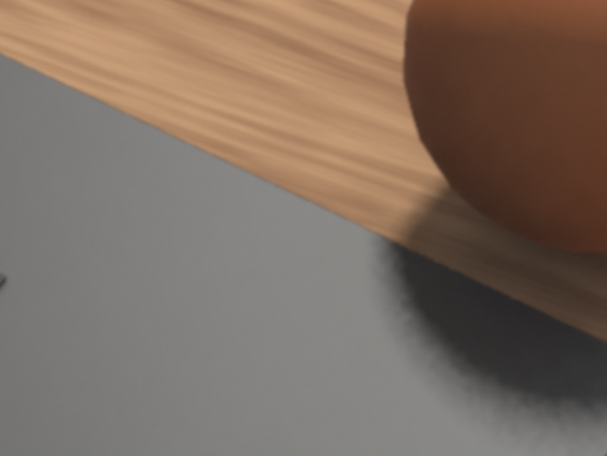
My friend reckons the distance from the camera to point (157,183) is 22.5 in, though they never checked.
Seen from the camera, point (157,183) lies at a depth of 28.5 in.
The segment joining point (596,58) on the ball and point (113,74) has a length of 4.1 in.
